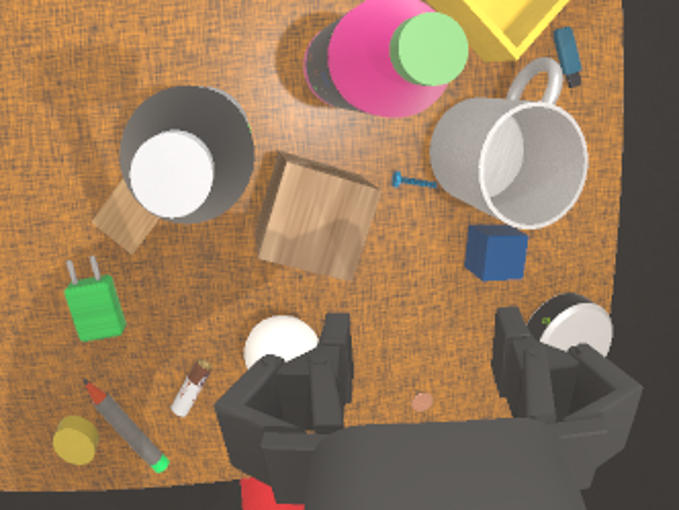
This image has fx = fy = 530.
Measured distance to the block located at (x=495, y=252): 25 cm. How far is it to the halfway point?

It works out to 12.5 cm.

